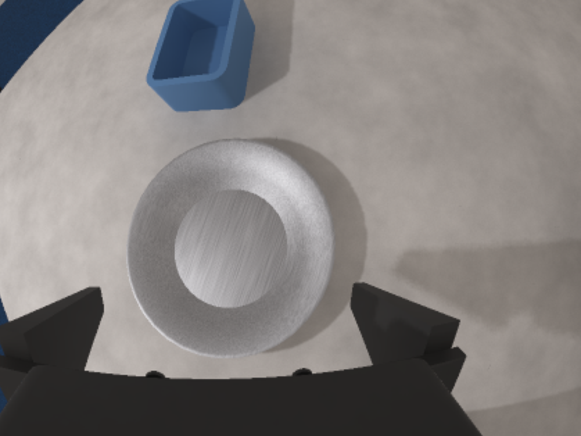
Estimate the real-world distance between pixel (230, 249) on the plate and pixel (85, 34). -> About 0.39 m
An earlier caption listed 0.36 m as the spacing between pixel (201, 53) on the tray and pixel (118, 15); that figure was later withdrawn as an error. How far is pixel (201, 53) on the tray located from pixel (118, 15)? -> About 0.19 m
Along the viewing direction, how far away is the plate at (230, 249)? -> About 0.25 m
